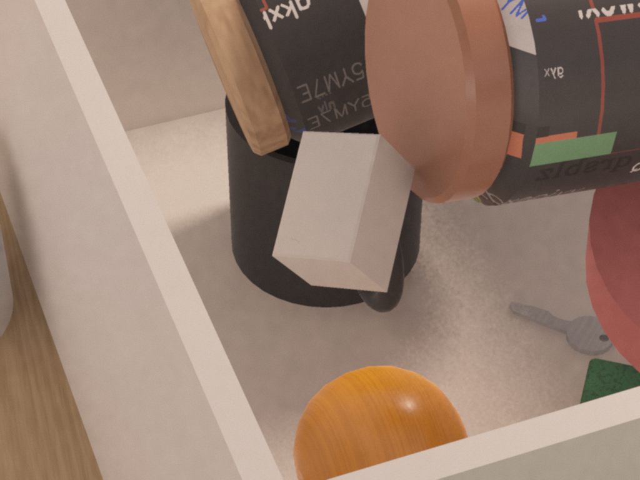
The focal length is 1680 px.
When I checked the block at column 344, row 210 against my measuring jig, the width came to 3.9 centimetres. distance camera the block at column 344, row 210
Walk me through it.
Real size ≈ 3.9 cm (given)
Endpoints: (287, 196), (402, 222)
Size in the image = √((402 − 287)² + (222 − 196)²) = 118 px
Distance from the camera = focal length × real size / size in the image = 1680 × 3.9 / 118 = 55.5 cm
